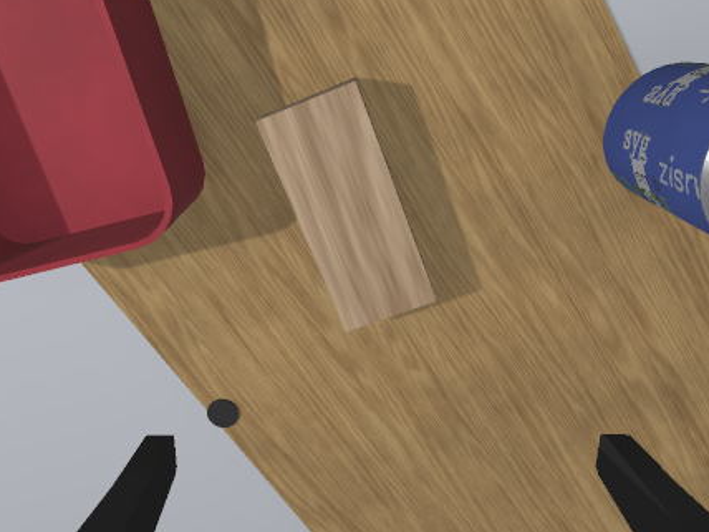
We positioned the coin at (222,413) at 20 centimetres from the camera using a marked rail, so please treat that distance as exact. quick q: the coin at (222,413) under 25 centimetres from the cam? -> Yes.
